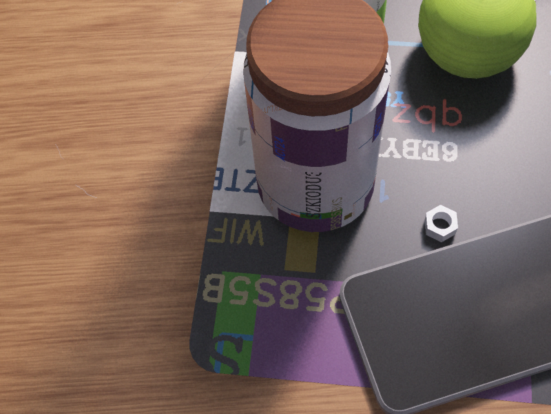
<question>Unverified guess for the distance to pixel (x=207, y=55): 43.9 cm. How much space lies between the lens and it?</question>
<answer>51.1 cm</answer>
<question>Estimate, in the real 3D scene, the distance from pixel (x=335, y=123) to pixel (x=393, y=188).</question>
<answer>12 cm</answer>
